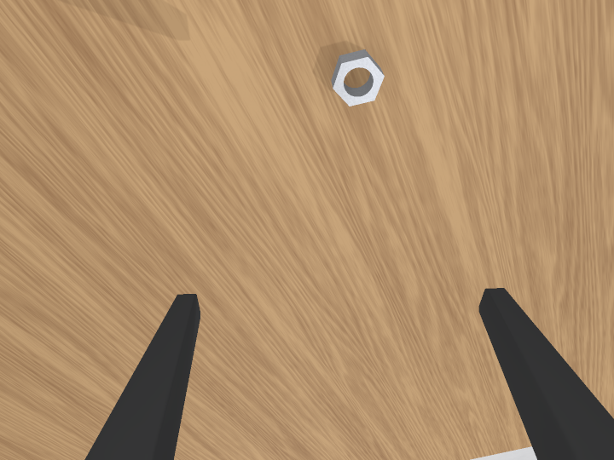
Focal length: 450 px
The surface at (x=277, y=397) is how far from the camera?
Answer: It's 361 mm away.
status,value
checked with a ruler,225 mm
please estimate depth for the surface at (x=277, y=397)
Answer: You said it's 225 mm.
